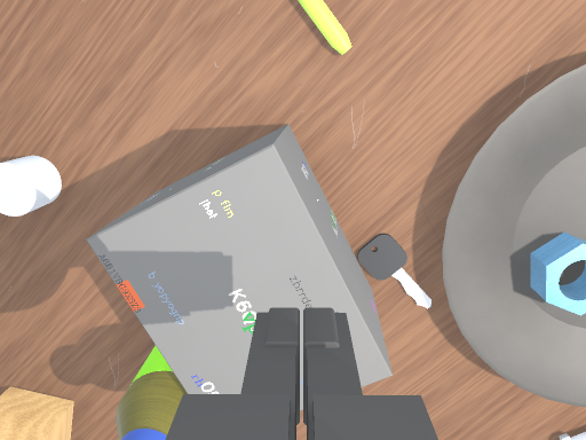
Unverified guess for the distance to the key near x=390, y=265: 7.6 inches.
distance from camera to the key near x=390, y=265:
11.2 inches.
